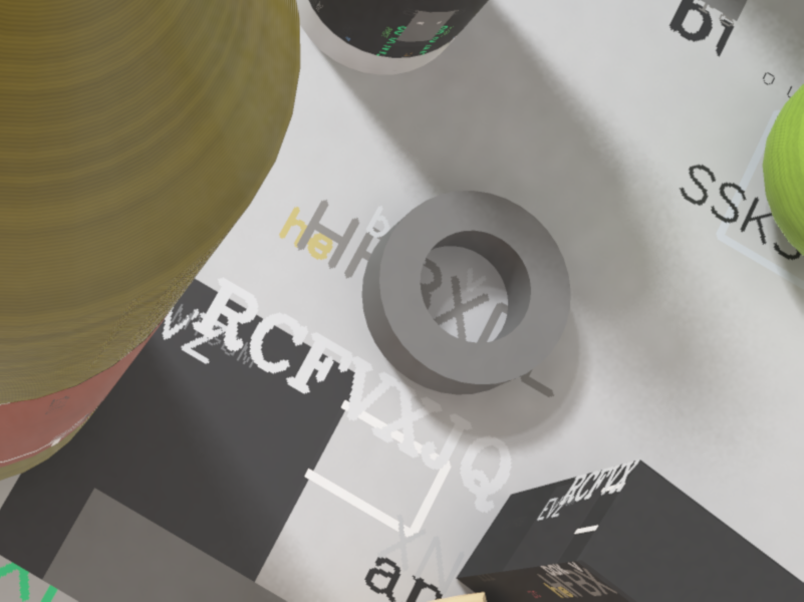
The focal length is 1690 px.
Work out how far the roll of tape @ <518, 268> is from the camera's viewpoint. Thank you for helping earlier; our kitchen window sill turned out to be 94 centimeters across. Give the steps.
Real span ≈ 5.8 cm
Opposite edges: (381, 350), (551, 236)
Span in pixels = sqrt((551 - 381)^2 + (350 - 236)^2) = 205 px
Depth = focal length * real span / span in pixels = 1690 * 5.8 / 205 = 47.8 cm
